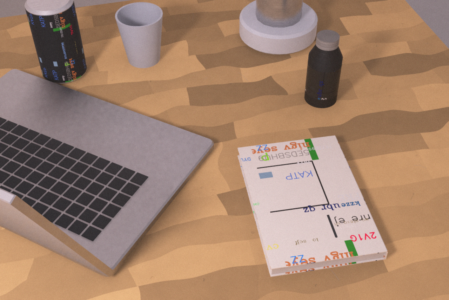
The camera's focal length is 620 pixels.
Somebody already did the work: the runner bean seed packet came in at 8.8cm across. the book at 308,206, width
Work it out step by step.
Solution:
Depth ≈ 71.7 cm
Edge pixels: (254, 219), (359, 190)
Span in pixels = √((359 - 254)² + (219 - 190)²) = 109 px
True span = depth × span in pixels / focal length = 71.7 × 109 / 620 = 12.6 cm
